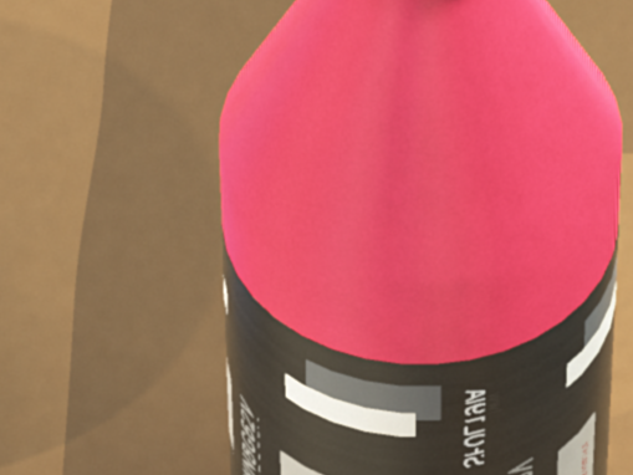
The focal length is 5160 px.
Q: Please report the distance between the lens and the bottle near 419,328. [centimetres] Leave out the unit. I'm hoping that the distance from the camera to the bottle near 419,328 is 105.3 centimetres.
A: 81.4
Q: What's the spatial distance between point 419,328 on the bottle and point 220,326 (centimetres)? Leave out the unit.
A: 17
